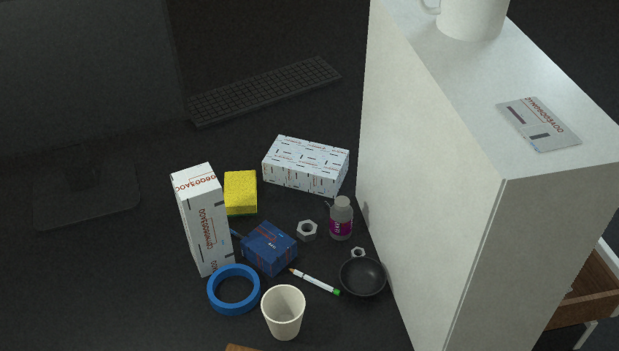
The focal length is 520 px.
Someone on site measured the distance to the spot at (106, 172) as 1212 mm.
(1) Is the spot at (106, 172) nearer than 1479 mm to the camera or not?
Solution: Yes
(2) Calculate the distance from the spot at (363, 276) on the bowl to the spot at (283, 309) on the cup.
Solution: 172 mm
